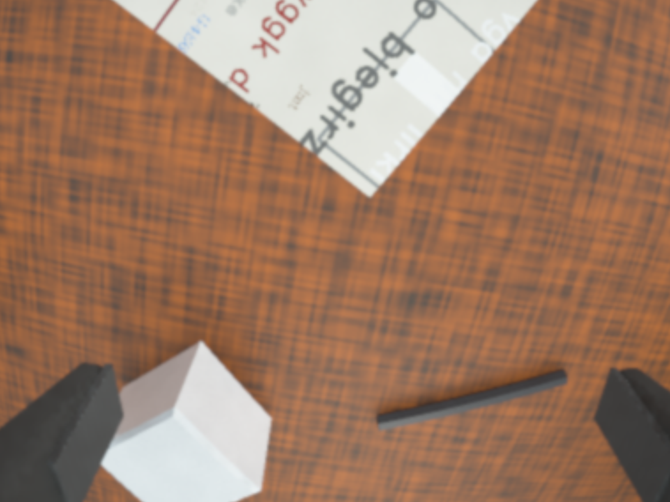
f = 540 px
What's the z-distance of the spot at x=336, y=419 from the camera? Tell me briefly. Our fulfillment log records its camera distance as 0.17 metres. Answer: The stated value is 0.17 metres.
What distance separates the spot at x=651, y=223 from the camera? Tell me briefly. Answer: It's 0.146 metres away.
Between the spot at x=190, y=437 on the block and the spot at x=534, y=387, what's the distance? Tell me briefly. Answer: I get 0.105 metres.
